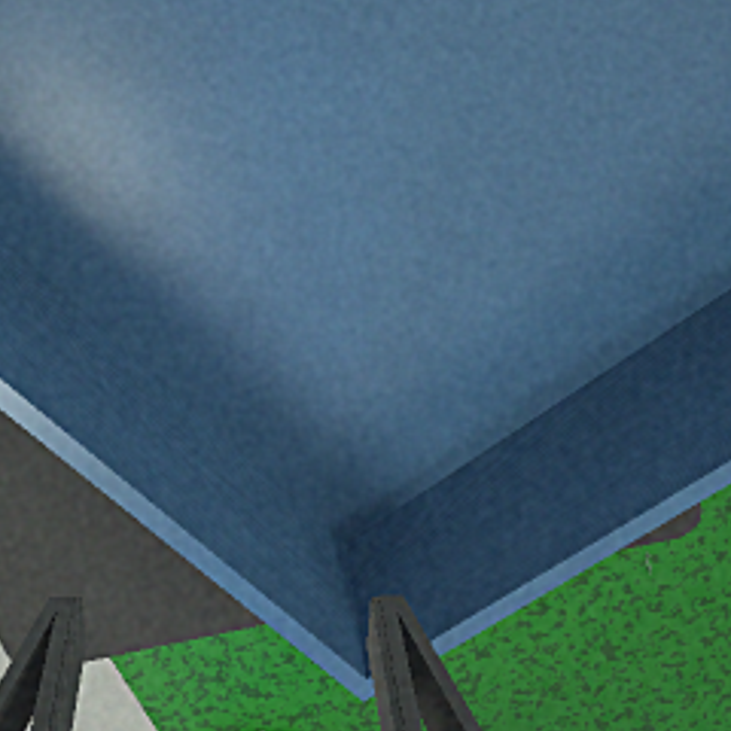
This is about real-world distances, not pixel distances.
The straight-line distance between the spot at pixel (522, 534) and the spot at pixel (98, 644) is 18.4 centimeters.
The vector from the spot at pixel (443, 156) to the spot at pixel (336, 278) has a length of 5.2 centimeters.
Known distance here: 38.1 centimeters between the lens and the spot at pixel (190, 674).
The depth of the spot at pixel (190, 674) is 38.1 centimeters.
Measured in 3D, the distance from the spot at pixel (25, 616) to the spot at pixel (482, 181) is 23 centimeters.
